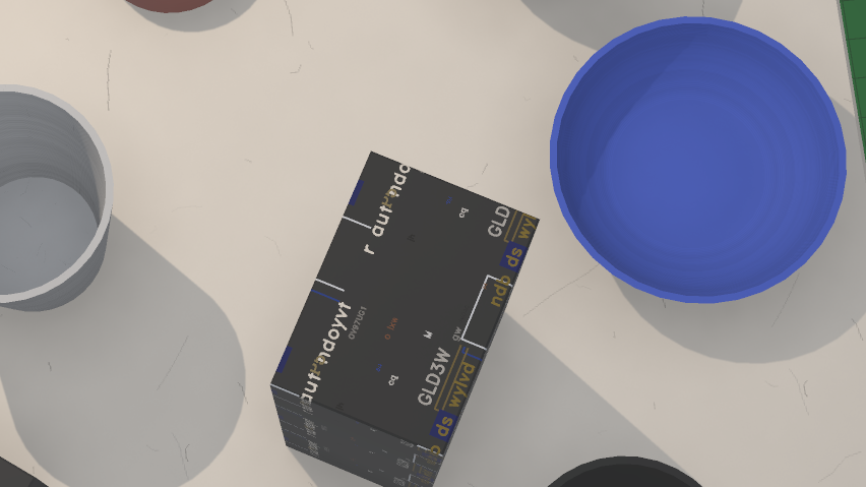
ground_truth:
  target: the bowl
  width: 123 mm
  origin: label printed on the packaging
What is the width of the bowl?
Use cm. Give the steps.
Real size ≈ 12.3 cm (from the question)
Answer: 12.3 cm
